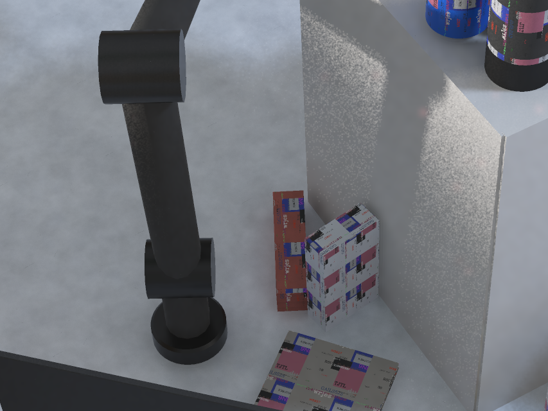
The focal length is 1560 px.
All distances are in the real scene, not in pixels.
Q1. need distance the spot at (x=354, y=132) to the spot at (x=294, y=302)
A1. Roughly 0.28 m.

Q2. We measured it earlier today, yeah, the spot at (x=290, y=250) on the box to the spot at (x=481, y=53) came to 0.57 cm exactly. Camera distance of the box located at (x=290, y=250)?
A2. That's 2.2 m.

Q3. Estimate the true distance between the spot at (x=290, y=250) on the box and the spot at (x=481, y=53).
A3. That 0.57 cm doesn't fit this picture. I'd estimate 0.57 m.

